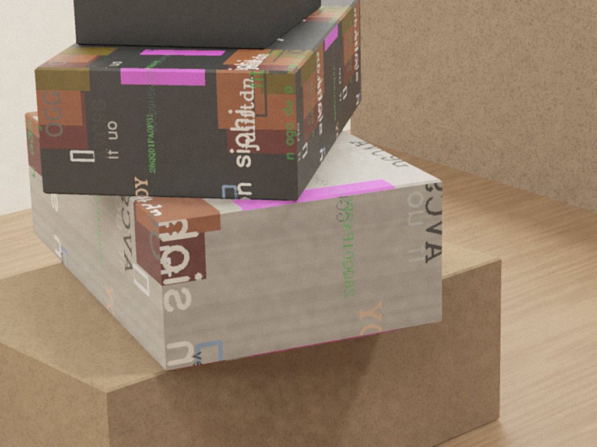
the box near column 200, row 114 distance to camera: 54.5 centimetres
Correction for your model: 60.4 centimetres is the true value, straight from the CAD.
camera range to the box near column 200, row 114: 60.4 centimetres
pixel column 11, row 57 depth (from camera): 374.7 centimetres
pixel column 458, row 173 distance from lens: 113.4 centimetres
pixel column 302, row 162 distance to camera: 61.4 centimetres
